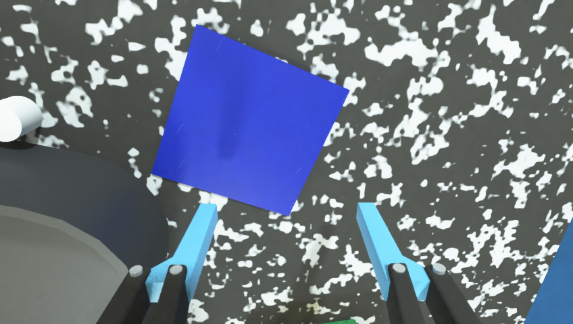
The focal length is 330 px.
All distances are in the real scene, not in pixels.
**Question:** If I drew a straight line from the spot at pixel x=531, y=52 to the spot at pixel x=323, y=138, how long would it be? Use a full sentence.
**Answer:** The segment joining the spot at pixel x=531, y=52 and the spot at pixel x=323, y=138 has a length of 0.126 m.

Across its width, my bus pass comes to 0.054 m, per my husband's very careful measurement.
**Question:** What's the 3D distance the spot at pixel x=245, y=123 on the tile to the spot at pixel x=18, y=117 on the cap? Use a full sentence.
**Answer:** The spot at pixel x=245, y=123 on the tile and the spot at pixel x=18, y=117 on the cap are 0.107 m apart.

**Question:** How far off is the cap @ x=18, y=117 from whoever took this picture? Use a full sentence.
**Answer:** The camera sees the cap @ x=18, y=117 at a depth of 0.155 m.

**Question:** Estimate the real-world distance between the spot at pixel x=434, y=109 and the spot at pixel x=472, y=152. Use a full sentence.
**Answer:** Between the spot at pixel x=434, y=109 and the spot at pixel x=472, y=152, the distance is 0.042 m.

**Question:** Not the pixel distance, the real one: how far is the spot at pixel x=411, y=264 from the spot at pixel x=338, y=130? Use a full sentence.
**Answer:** As the crow flies, the spot at pixel x=411, y=264 to the spot at pixel x=338, y=130 is 0.088 m.

